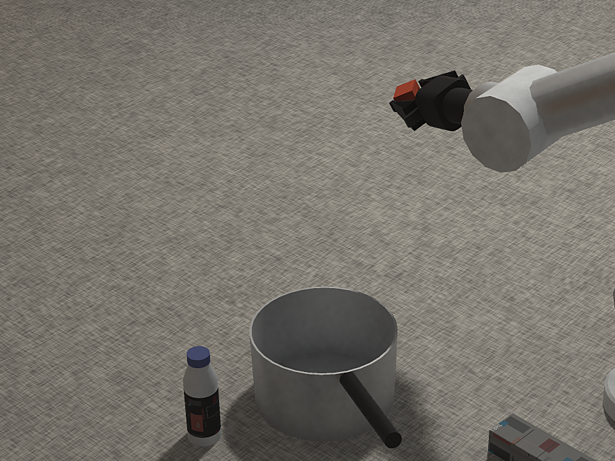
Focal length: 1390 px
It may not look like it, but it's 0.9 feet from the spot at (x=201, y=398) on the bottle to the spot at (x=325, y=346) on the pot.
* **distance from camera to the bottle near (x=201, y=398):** 6.2 feet.
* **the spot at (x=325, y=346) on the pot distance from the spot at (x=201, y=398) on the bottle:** 0.9 feet.
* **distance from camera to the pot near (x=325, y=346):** 6.8 feet.
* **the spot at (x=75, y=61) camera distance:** 9.8 feet.
